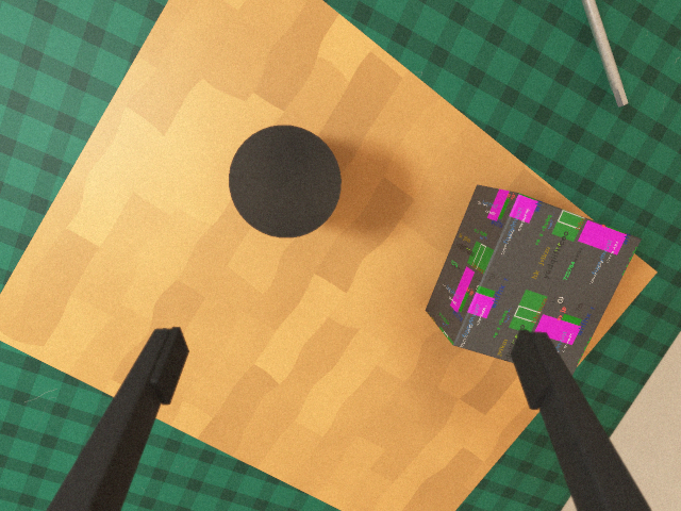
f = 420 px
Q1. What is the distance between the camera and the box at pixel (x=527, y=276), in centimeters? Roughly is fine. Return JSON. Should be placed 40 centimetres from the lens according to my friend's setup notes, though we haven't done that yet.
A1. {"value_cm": 21}

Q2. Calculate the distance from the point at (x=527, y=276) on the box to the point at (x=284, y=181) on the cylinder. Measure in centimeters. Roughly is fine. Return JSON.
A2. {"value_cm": 13}

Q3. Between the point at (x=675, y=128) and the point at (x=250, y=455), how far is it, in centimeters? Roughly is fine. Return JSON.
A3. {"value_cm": 33}

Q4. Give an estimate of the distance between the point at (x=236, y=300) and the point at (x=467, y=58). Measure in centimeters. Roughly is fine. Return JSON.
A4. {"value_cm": 19}

